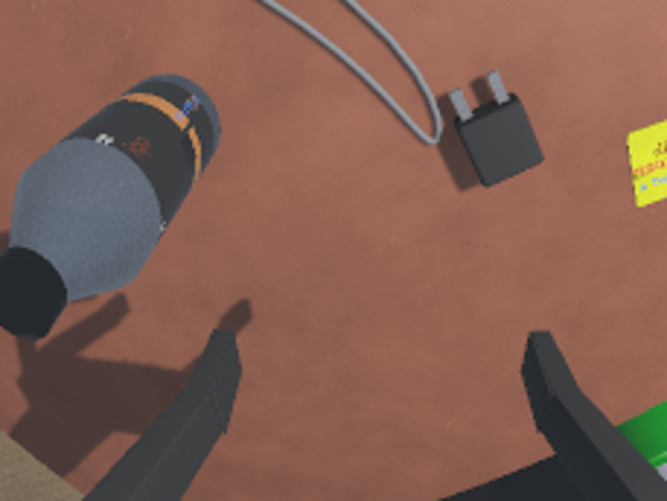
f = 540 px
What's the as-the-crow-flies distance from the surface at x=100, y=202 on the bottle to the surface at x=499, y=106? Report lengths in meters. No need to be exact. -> 0.2
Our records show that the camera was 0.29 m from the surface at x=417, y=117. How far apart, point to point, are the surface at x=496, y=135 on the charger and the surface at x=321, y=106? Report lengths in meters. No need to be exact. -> 0.1
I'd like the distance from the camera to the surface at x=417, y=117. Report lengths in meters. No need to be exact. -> 0.29
